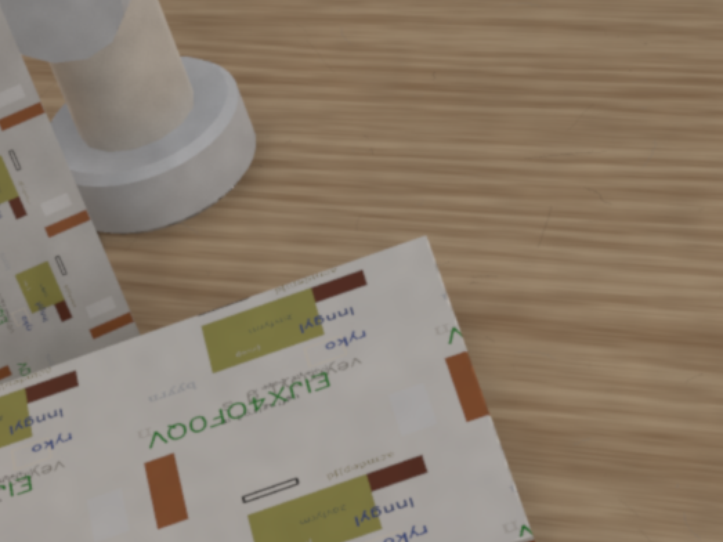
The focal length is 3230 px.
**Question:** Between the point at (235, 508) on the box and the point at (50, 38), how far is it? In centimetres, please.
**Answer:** 26.8

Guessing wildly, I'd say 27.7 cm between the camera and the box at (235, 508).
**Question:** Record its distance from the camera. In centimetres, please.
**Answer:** 123.5

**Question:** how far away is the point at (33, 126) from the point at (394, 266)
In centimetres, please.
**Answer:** 15.8

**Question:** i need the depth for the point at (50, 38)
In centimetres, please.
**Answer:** 140

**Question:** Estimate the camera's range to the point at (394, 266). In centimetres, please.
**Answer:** 132.6

